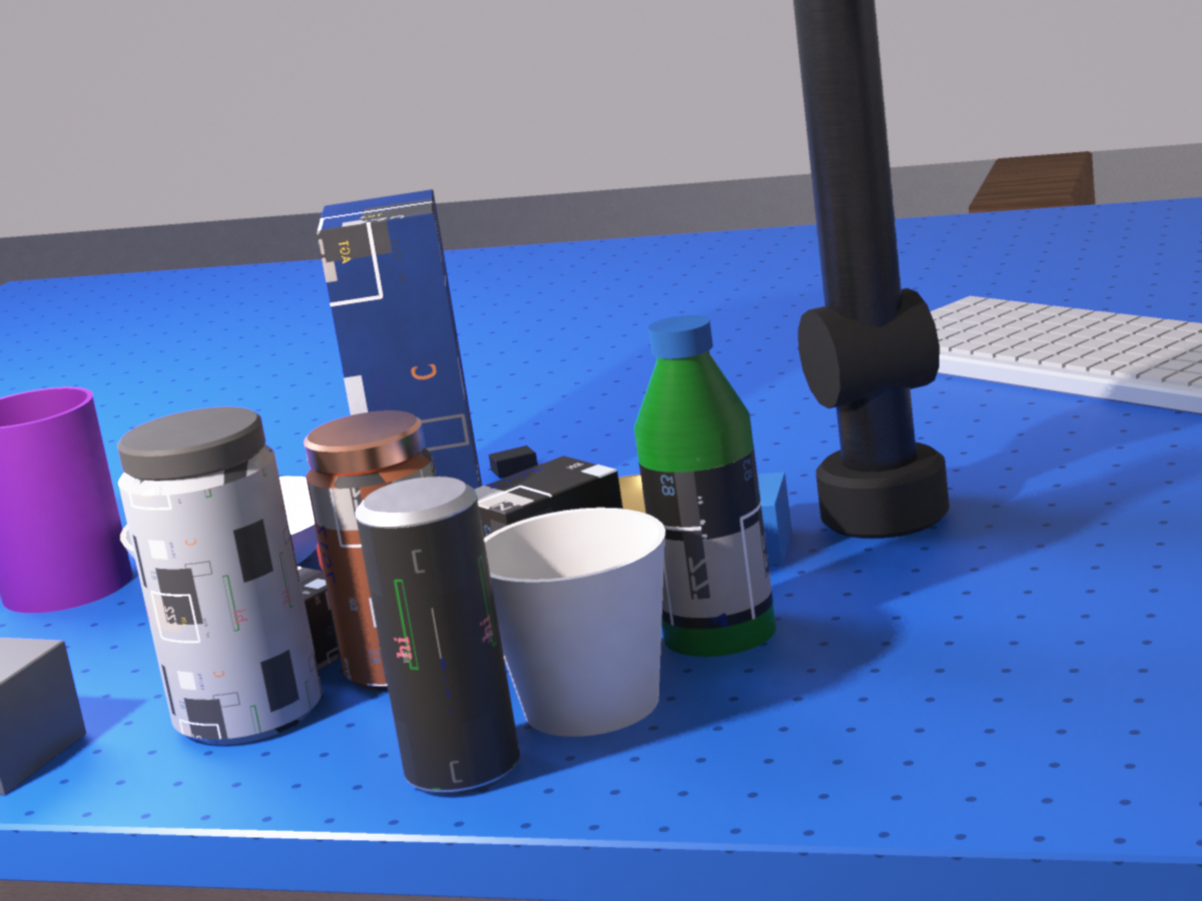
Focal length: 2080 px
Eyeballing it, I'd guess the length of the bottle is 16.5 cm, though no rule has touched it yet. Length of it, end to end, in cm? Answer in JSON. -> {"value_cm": 16.8}
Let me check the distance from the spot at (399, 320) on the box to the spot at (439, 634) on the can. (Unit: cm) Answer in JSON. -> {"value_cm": 34}
